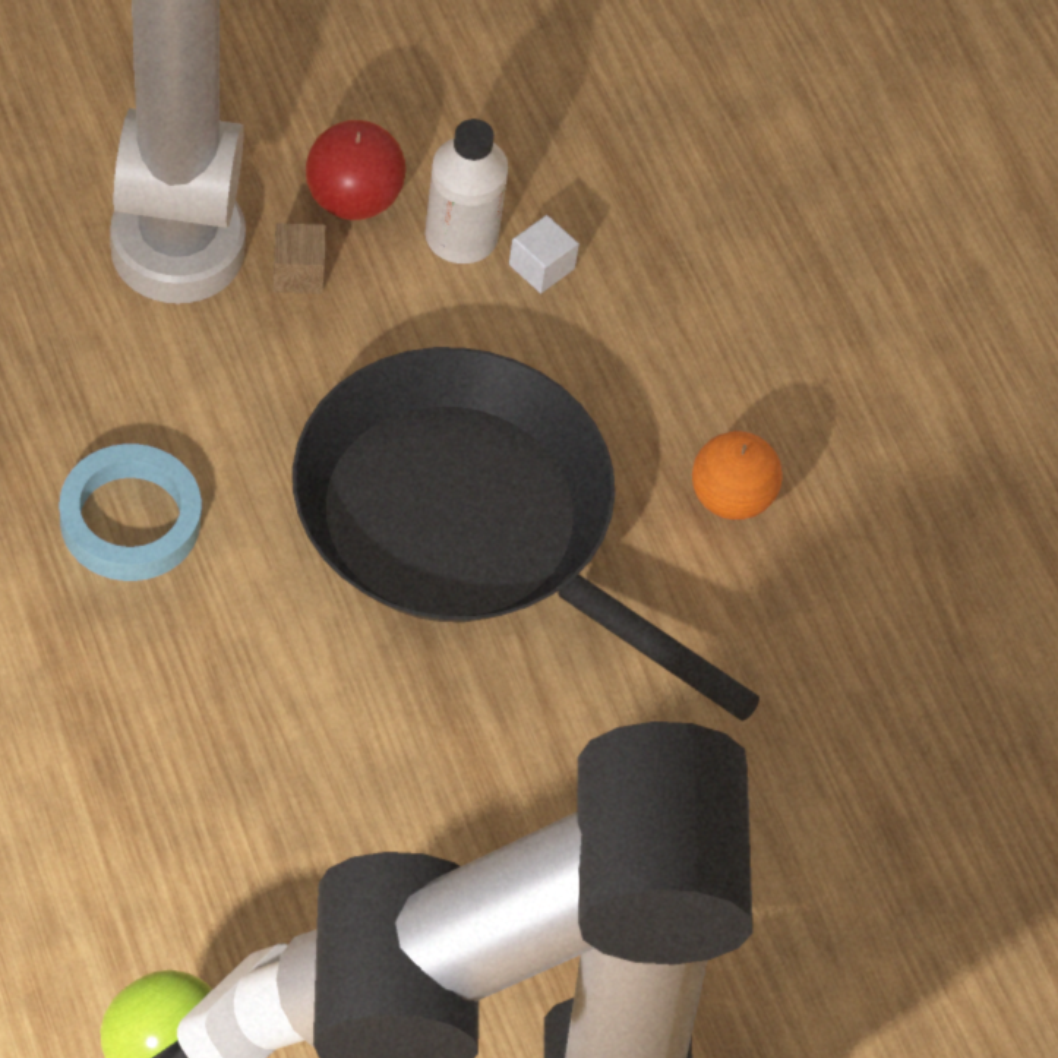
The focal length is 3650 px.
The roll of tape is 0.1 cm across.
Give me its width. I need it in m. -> Roughly 0.1 m. The 0.1 cm figure must have the wrong number or unit.
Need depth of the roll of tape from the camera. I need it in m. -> 2.75 m
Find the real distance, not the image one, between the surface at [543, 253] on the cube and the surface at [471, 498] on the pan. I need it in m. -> 0.21 m
